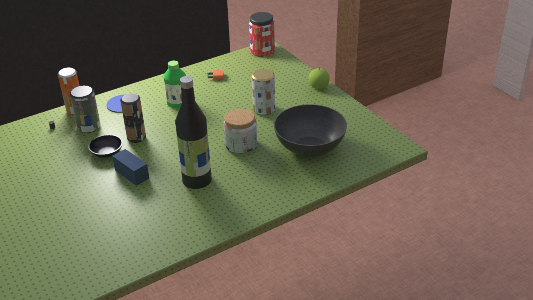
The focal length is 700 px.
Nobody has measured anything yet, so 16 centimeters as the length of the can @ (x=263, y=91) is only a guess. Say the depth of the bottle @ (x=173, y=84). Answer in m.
2.05 m
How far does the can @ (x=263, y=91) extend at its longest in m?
0.13 m
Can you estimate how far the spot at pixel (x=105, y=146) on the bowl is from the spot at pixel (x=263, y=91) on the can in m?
0.47 m
